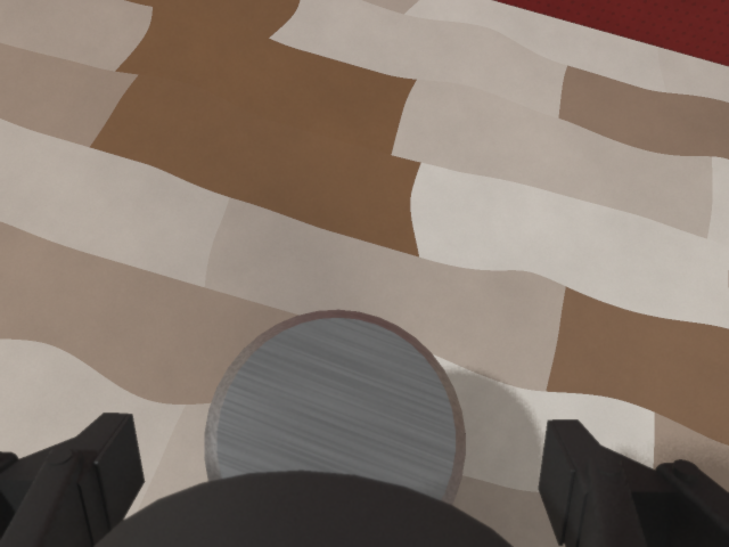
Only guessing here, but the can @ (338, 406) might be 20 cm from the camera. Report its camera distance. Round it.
16 cm.
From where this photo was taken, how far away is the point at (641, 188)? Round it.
33 cm.
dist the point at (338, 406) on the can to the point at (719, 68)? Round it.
38 cm.
